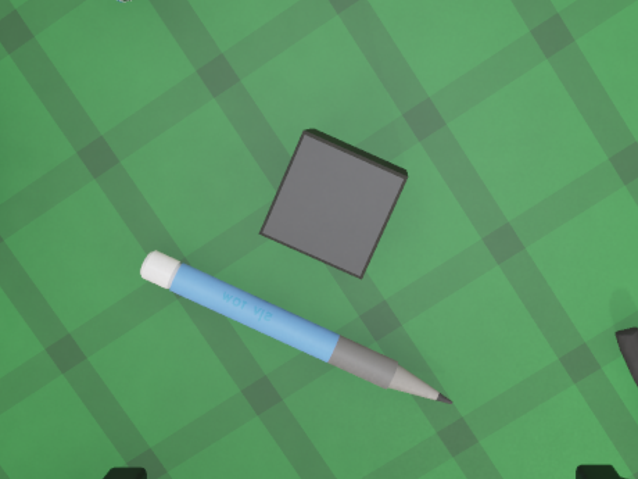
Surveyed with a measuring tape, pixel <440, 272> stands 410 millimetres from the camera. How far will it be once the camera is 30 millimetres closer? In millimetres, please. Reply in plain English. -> It works out to 380 millimetres.
